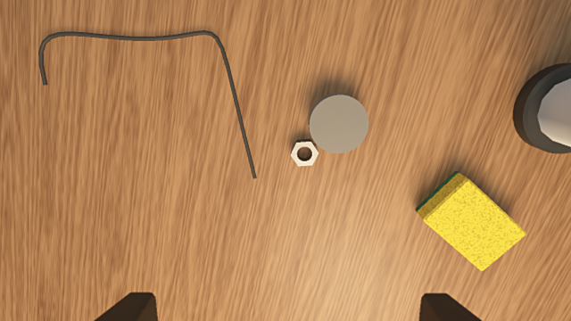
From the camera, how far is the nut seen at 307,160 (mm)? 376 millimetres
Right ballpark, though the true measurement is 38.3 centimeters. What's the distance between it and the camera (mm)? 383 millimetres
